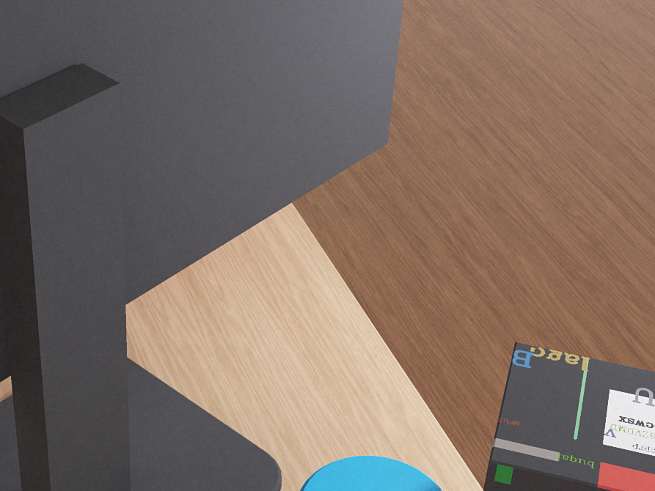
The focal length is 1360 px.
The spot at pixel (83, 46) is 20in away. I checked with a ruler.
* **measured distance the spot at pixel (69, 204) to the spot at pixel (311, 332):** 10.5in
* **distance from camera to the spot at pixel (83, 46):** 20in
